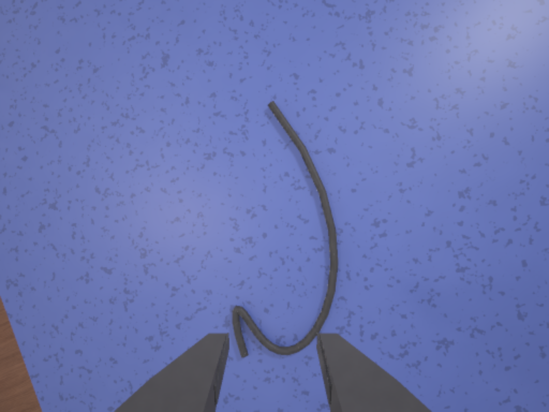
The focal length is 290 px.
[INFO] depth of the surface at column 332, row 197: 23.3 centimeters.
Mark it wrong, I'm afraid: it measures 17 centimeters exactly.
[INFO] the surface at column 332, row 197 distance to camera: 17 centimeters.
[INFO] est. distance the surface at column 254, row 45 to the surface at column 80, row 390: 24.3 centimeters.
